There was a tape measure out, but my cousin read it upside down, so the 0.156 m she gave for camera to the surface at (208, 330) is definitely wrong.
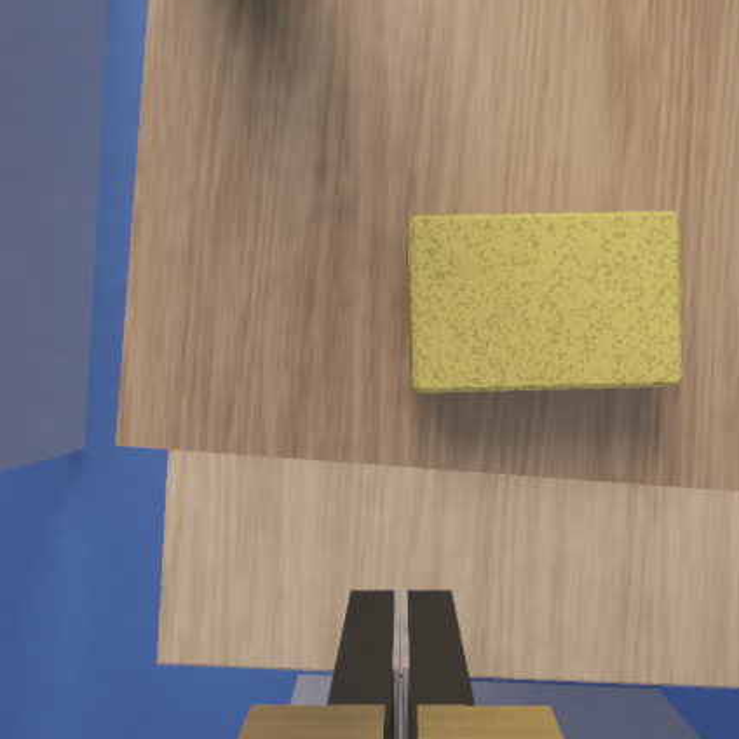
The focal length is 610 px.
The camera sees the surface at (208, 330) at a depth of 0.275 m.
